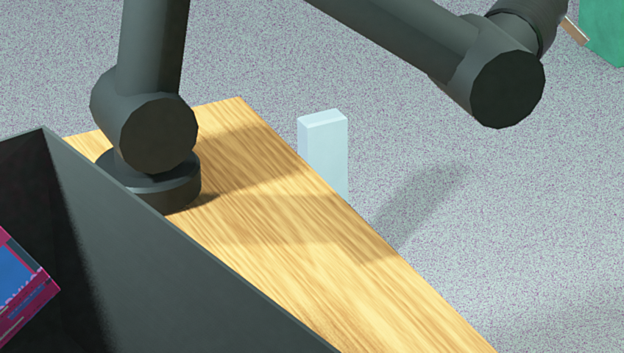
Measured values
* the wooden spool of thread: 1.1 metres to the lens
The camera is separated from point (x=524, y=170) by 3.35 metres.
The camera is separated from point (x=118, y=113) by 1.84 metres.
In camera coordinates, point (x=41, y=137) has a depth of 1.6 metres.
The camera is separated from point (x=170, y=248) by 1.46 metres.
